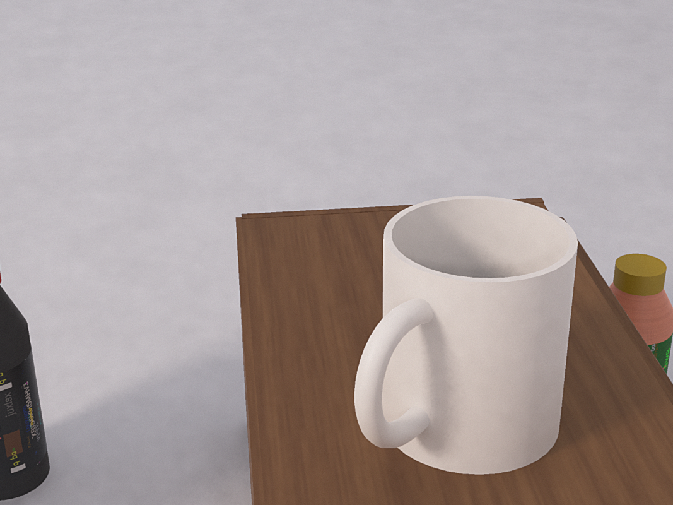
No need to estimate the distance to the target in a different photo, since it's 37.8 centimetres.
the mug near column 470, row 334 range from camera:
41.8 centimetres.
